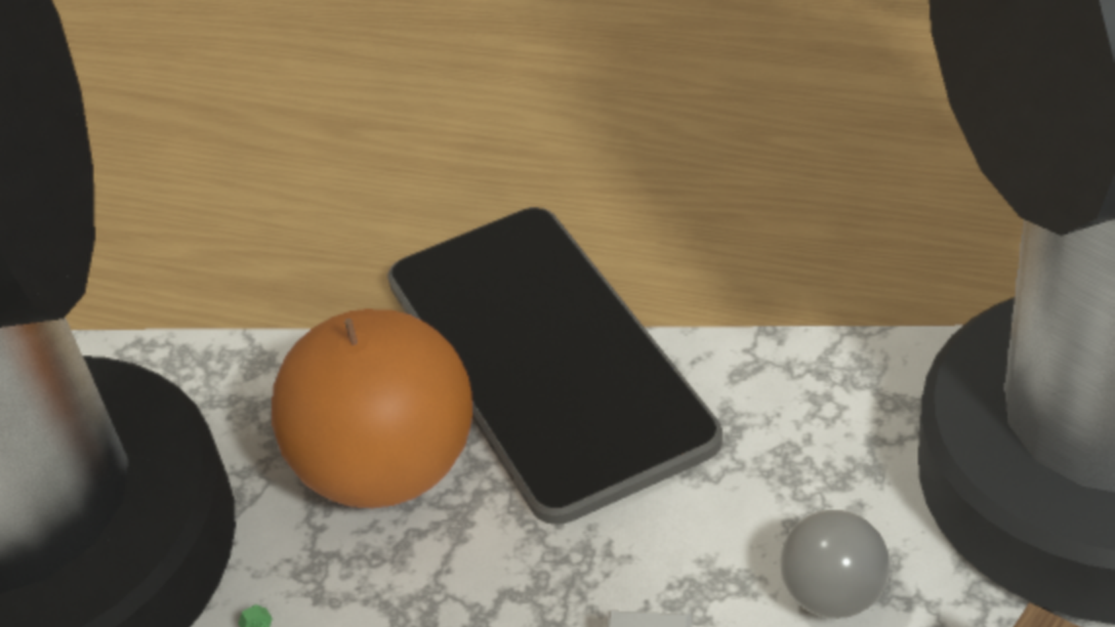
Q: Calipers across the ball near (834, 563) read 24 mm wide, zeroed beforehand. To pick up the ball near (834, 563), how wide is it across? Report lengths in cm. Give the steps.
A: Physical size ≈ 2.4 cm (from the question)
So the width is 2.4 cm.
